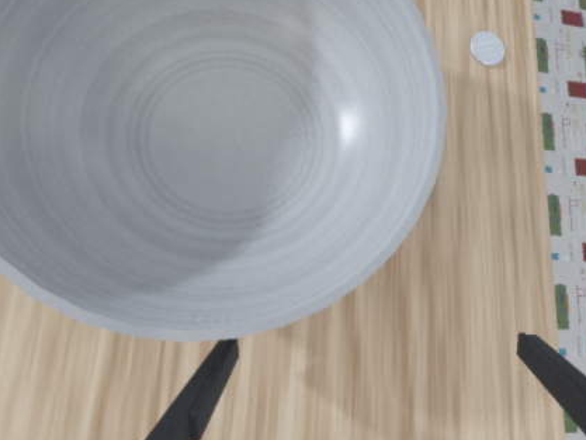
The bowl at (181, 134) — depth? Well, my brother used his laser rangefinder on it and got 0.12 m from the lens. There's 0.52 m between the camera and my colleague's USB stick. 0.12 m
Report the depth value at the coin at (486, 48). Approx. 0.134 m
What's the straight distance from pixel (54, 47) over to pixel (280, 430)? Approx. 0.125 m
